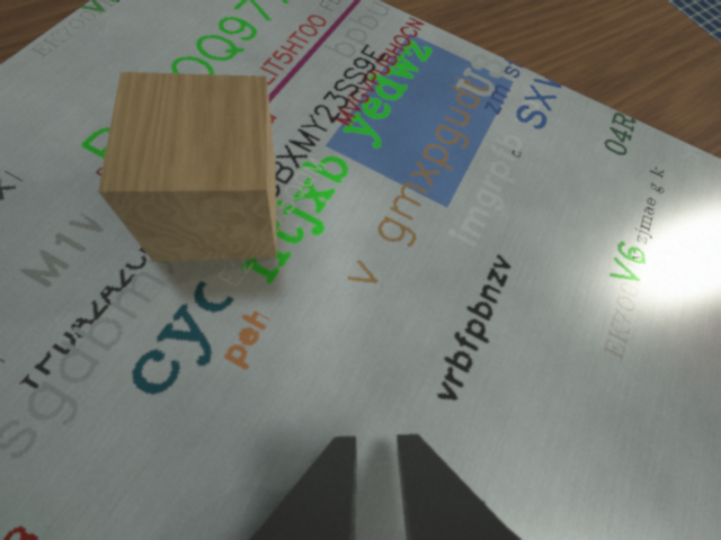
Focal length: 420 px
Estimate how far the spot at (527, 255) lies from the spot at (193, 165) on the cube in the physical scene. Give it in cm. 13 cm
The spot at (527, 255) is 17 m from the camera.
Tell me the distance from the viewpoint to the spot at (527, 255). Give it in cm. I think there's been a mix-up: it looks like 17 cm, not 17 m.
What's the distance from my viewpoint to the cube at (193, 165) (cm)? 12 cm
